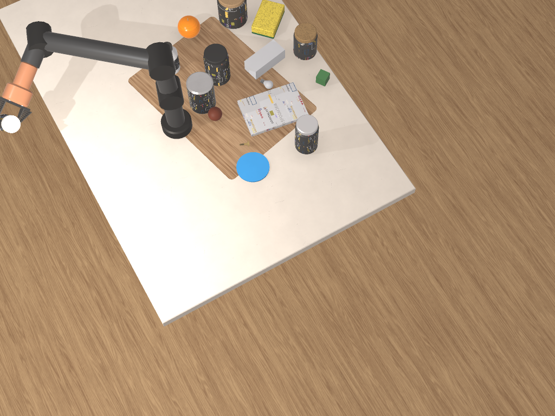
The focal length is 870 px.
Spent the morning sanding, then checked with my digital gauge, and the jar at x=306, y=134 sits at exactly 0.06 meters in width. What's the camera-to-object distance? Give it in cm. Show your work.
Real size: about 6.0 cm (from the question)
Edge pixels: (295, 134), (318, 134)
Apparent size = 318 - 295 = 23 px
Distance from the camera = focal length * real size / apparent size = 870 * 6.0 / 23 = 227.0 cm
